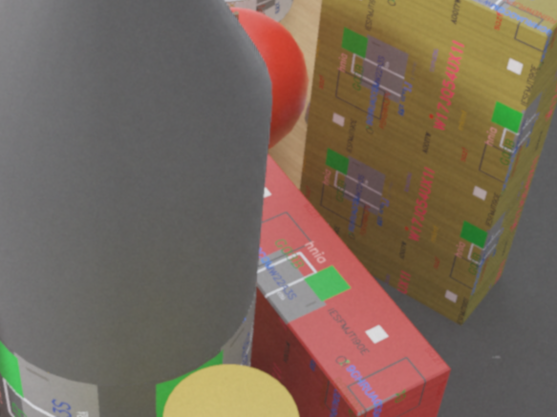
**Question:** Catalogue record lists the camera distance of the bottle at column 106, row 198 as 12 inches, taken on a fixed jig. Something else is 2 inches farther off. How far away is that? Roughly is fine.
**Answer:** 14 inches

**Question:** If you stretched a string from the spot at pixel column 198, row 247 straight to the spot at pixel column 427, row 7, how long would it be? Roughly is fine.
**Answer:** approximately 7 inches

